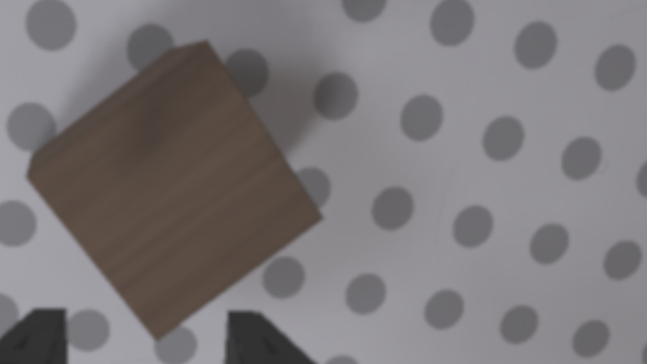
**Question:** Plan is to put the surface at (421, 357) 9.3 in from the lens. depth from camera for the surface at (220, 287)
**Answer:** 5.9 in

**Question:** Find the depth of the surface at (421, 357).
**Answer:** 8.9 in

